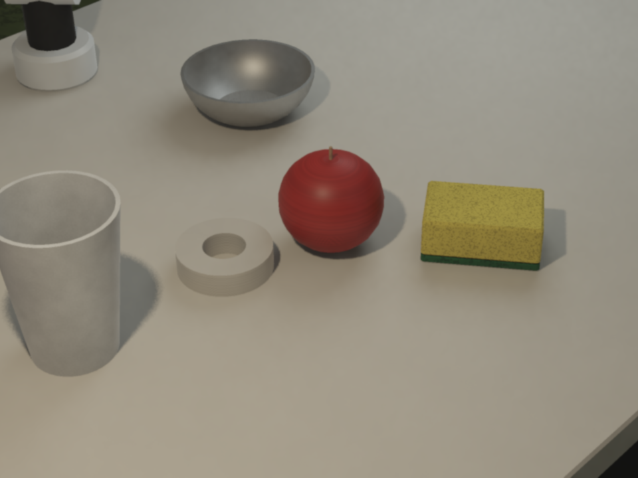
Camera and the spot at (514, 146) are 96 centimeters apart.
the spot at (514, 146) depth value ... 96 centimeters
